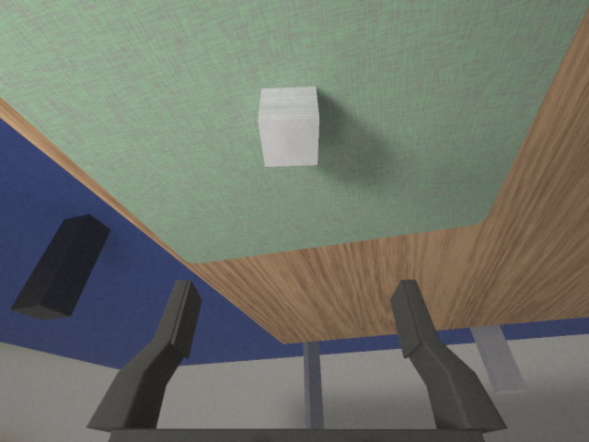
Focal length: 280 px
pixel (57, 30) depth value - 18 centimeters
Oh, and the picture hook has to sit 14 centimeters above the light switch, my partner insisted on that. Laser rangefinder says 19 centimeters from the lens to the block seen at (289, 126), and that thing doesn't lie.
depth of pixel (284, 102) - 20 centimeters
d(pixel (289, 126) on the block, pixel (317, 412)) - 244 centimeters
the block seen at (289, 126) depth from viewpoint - 19 centimeters
